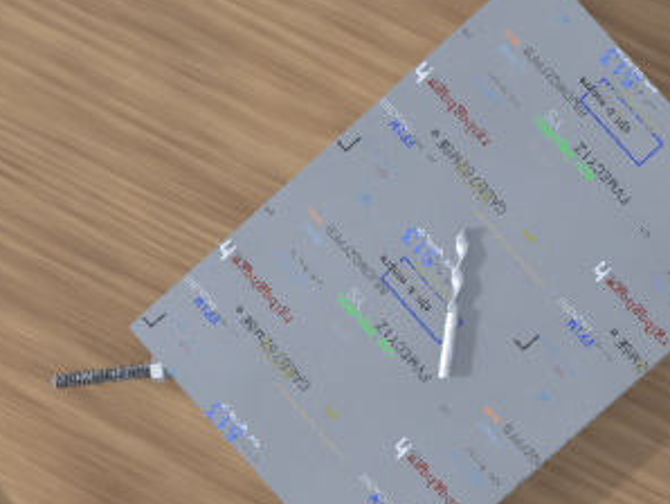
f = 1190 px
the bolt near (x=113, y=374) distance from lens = 48 centimetres
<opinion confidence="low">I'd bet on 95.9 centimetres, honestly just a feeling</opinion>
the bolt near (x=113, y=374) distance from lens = 48 centimetres
